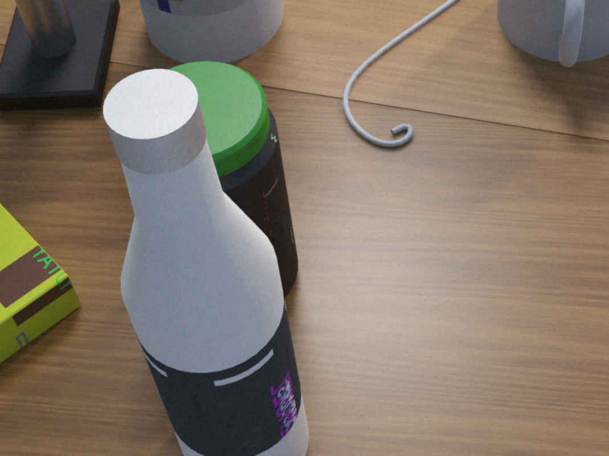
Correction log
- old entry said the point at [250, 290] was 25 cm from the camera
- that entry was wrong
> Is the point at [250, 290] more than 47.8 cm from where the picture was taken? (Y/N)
N.
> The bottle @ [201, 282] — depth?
39.2 cm.
